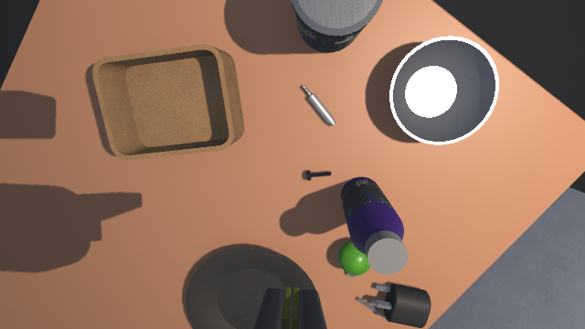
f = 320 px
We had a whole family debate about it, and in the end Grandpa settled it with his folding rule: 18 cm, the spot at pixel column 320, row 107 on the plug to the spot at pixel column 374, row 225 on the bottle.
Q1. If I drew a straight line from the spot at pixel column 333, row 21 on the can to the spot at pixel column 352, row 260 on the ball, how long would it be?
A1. Around 30.7 cm.

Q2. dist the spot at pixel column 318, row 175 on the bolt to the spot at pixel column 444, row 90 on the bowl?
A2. Around 20.1 cm.

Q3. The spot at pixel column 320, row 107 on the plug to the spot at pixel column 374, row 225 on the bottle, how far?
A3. 18 cm.

